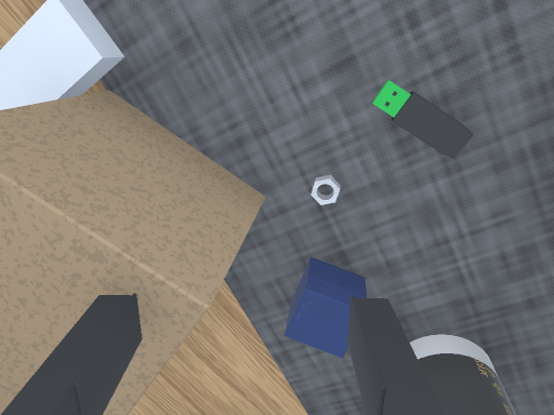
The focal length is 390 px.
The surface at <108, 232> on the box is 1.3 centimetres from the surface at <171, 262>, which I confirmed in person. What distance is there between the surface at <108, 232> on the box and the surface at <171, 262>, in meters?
Based on your figure, 0.013m.
